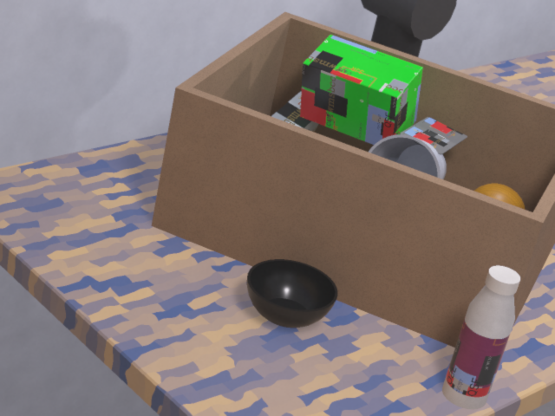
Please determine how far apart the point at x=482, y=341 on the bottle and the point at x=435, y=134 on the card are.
1.1 feet

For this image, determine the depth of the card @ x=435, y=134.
4.9 feet

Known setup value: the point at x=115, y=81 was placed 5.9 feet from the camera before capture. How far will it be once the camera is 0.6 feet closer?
5.3 feet

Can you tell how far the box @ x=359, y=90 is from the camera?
4.9 feet

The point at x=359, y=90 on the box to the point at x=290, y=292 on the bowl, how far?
0.8 feet

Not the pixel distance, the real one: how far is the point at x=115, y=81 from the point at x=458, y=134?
1.7 feet

